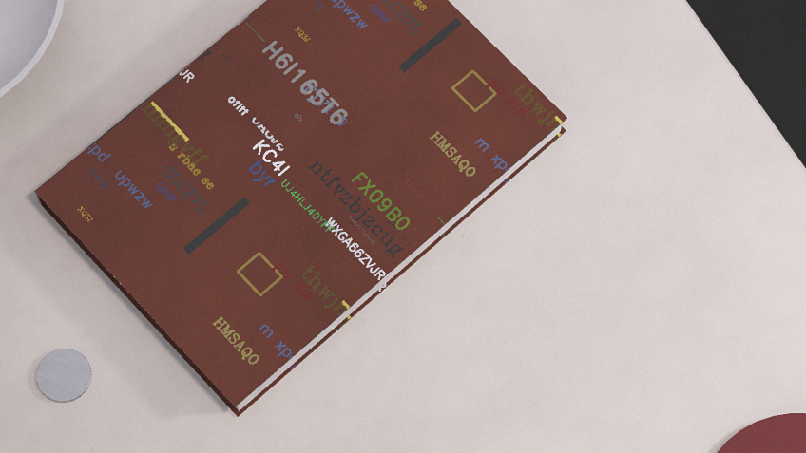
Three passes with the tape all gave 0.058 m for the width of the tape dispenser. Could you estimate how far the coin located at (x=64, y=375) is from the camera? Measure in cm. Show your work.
True span ≈ 2.4 cm
Opposite edges: (44, 394), (83, 355)
Apparent span = √((83 - 44)² + (394 - 355)²) = 55 px
Focal length ≈ 2650 px
Depth = focal length · true span / apparent span = 2650 · 2.4 / 55 = 115.6 cm
